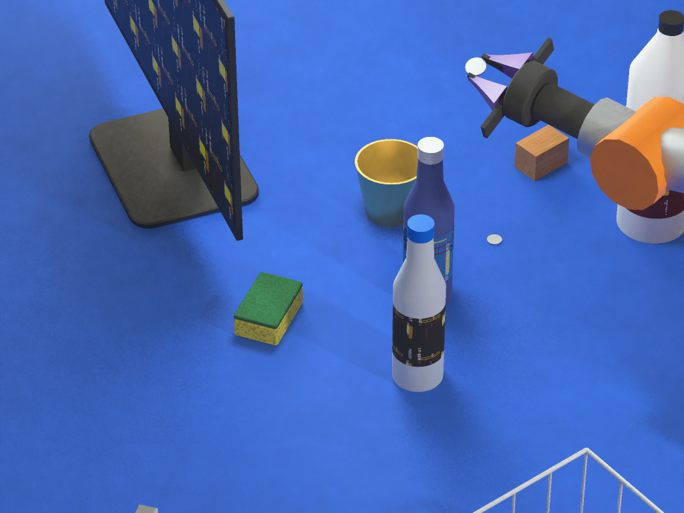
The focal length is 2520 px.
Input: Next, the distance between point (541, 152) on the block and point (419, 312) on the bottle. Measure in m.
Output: 0.43 metres
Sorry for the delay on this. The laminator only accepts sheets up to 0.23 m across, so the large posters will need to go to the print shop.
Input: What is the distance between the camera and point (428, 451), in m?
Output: 2.85 metres
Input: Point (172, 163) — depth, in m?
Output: 3.23 metres
